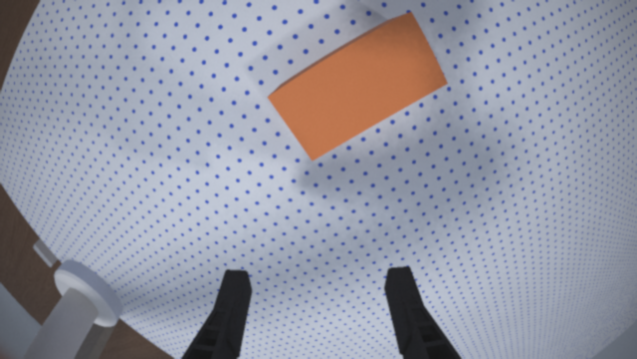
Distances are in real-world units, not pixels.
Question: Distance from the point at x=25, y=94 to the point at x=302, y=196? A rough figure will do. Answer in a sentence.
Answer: The straight-line distance between the point at x=302, y=196 and the point at x=25, y=94 is 24 cm.

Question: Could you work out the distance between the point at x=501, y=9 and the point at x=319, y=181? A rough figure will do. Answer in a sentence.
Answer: Going straight from the point at x=501, y=9 to the point at x=319, y=181 covers 15 cm.

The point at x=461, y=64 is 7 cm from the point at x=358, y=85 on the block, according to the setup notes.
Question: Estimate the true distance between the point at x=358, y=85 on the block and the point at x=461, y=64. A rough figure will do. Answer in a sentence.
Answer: The distance from the point at x=358, y=85 on the block to the point at x=461, y=64 is 7 cm.

